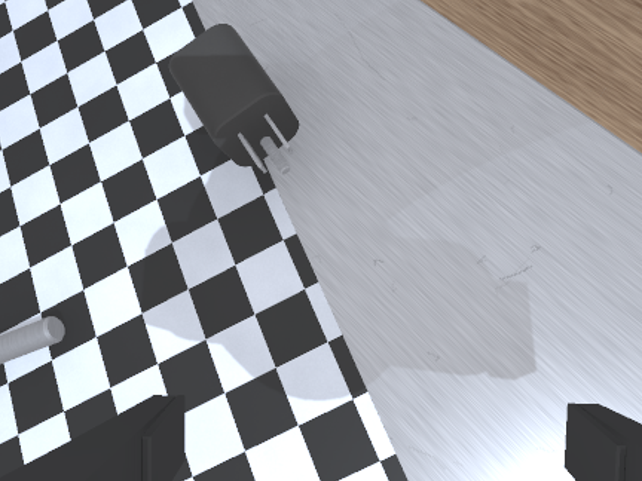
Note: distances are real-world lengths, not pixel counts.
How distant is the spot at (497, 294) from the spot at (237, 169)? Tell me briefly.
The distance is about 4.8 inches.
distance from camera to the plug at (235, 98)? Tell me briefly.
It's roughly 7 inches from the lens.
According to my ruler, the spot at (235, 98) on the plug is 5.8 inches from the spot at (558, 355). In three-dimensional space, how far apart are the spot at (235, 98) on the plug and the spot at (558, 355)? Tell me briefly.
5.8 inches
